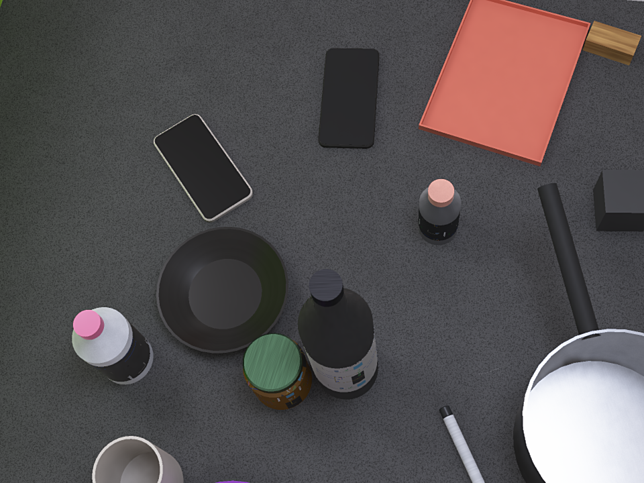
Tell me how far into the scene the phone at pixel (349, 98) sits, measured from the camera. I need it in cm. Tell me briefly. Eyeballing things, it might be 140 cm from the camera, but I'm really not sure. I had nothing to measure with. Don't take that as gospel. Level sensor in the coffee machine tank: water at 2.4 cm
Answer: The camera is 118.3 cm from the phone at pixel (349, 98).
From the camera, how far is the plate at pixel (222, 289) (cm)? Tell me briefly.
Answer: It's roughly 109.9 cm from the lens.
